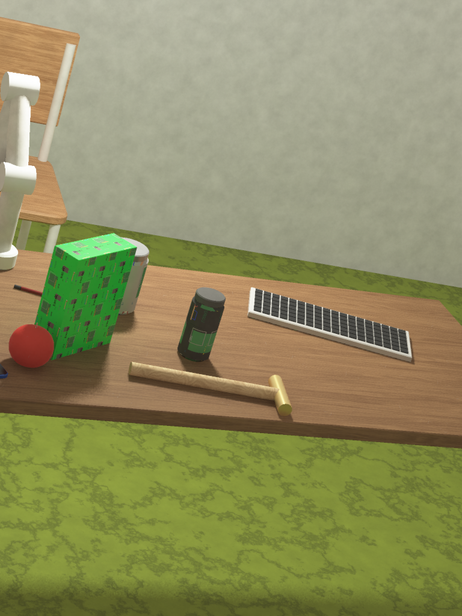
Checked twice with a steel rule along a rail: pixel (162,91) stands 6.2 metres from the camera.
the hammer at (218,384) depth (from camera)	3.4 metres
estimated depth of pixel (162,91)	6.2 metres
